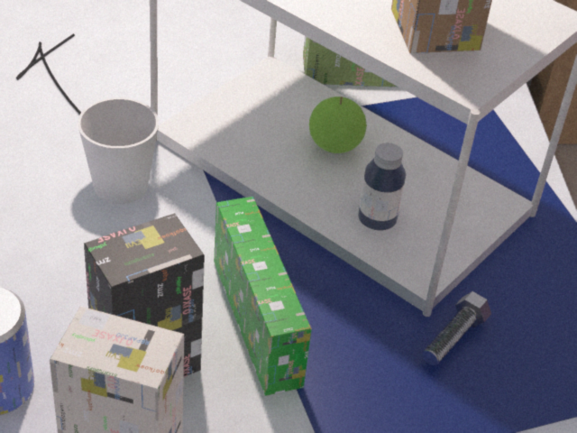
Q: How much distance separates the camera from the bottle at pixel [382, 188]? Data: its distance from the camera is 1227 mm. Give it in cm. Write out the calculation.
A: Depth = 122.7 cm (given)
Answer: 122.7 cm
